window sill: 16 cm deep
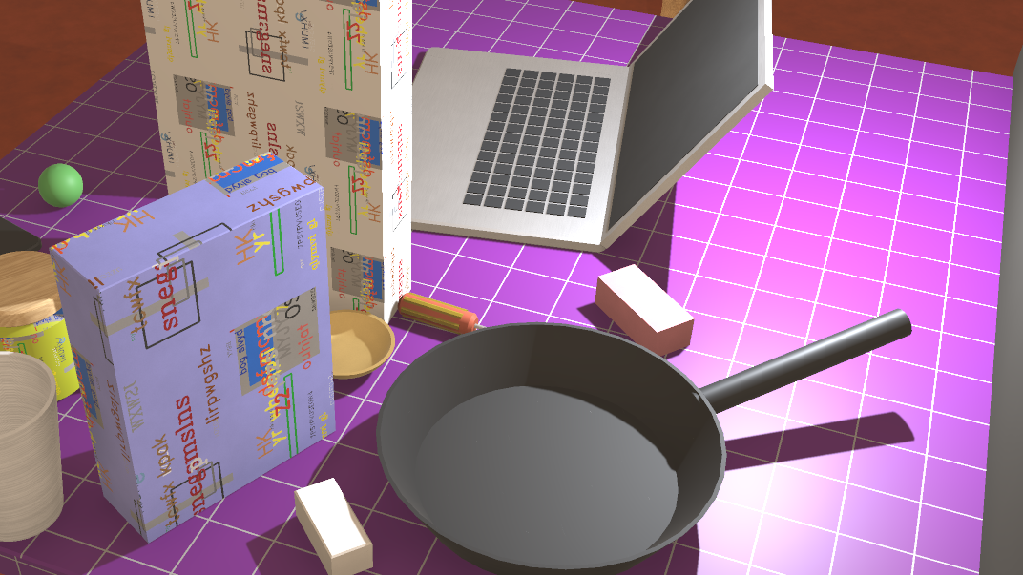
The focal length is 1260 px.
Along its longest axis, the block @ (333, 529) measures 6.8 cm.
